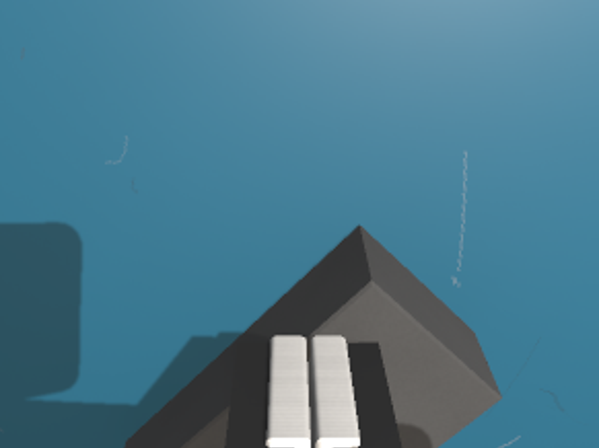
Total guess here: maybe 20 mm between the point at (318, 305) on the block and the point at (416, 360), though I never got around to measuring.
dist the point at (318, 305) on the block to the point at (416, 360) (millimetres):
23
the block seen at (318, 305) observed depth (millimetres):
141
